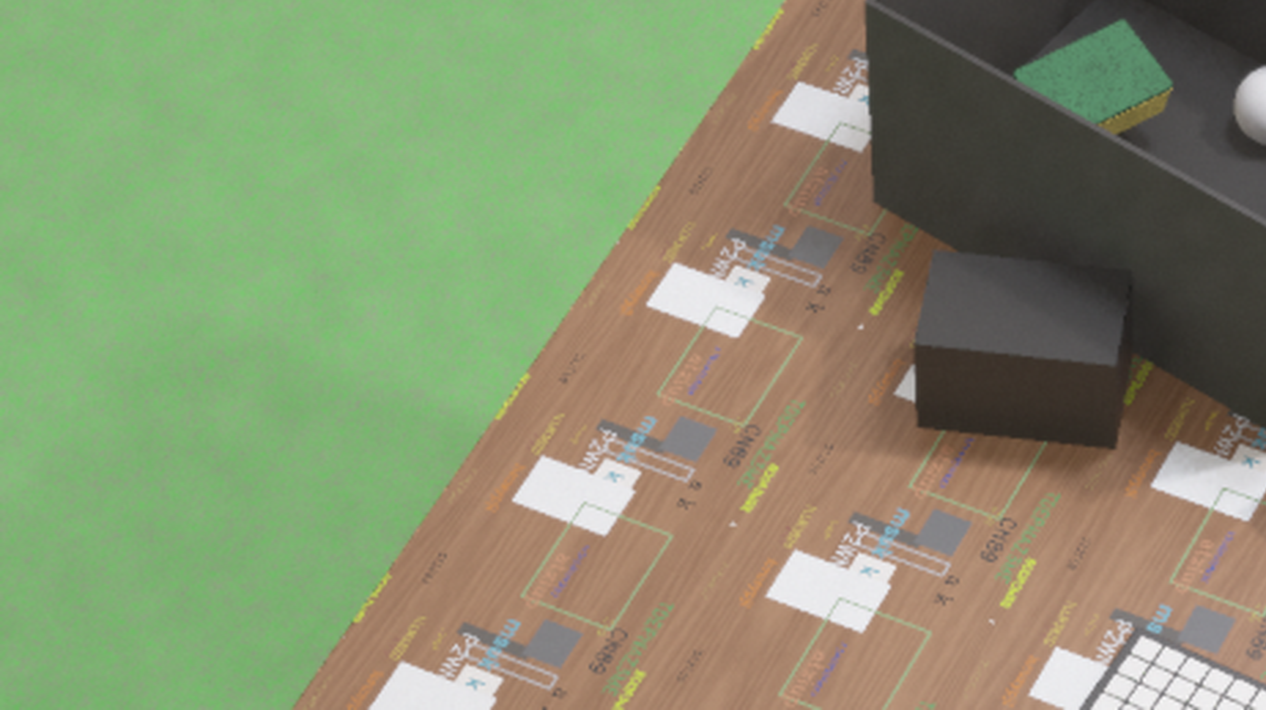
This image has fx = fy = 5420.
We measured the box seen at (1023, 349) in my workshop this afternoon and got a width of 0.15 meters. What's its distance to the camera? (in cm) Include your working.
Actual span ~ 15.0 cm (from the question)
Opposite edges: (917, 337), (1129, 361)
Span in pixels = sqrt((1129 - 917)**2 + (361 - 337)**2) = 213 px
Distance from the camera = focal length * actual span / span in pixels = 5420 * 15.0 / 213 = 381.7 cm
